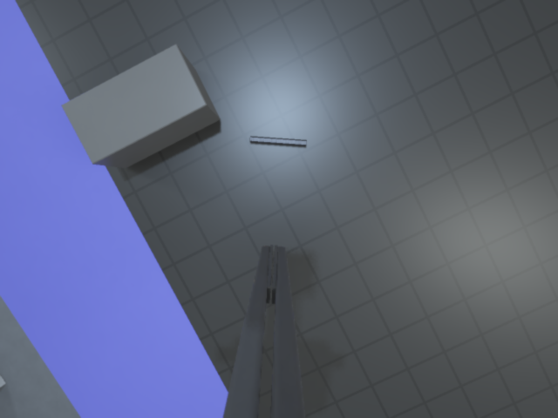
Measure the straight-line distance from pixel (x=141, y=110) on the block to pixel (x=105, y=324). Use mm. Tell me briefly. Around 187 millimetres.
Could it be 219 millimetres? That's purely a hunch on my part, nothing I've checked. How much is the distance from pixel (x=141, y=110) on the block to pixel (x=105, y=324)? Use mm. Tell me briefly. 187 millimetres or so.
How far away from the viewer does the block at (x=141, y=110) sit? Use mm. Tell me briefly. That's 202 millimetres.
